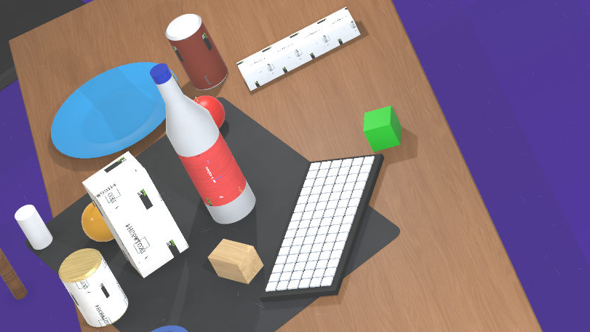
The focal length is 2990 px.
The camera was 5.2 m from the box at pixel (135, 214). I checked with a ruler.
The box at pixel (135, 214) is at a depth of 5.2 m.
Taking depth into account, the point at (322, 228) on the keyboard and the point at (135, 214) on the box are 0.3 m apart.
